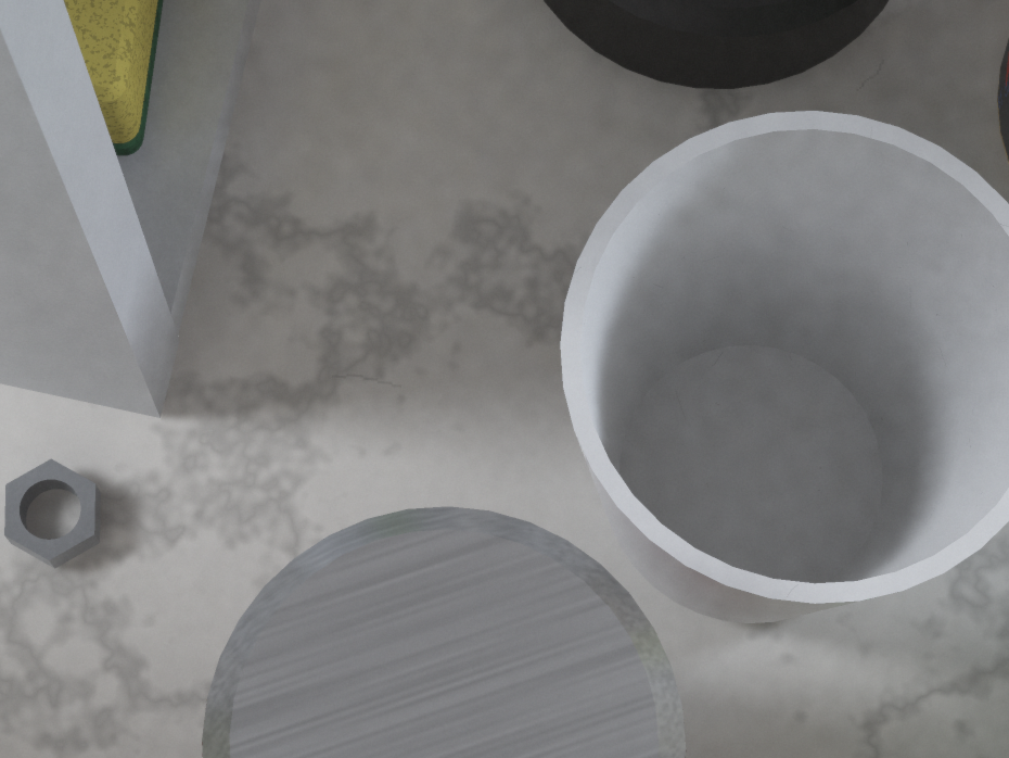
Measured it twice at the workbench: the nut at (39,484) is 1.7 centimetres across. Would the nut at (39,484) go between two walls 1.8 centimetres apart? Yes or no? yes
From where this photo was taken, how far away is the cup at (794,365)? It's 48.7 centimetres away.
